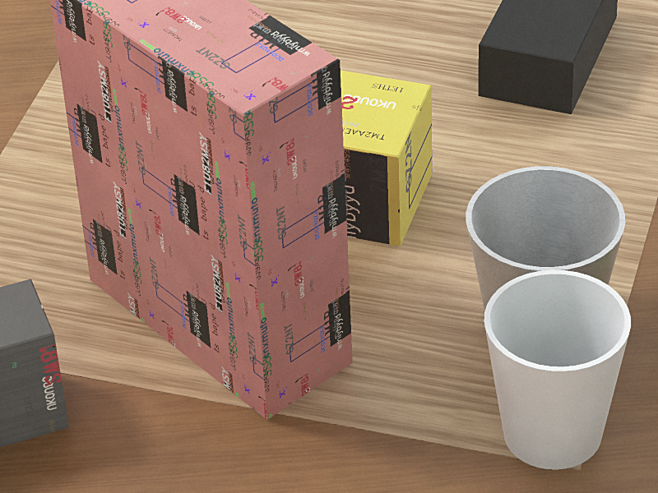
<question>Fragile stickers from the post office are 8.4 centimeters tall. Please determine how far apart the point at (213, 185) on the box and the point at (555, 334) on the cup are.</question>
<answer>About 20.2 centimeters</answer>
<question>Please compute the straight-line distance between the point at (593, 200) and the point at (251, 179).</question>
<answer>About 22.3 centimeters</answer>
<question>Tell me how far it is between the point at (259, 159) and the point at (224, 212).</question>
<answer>About 4.8 centimeters</answer>
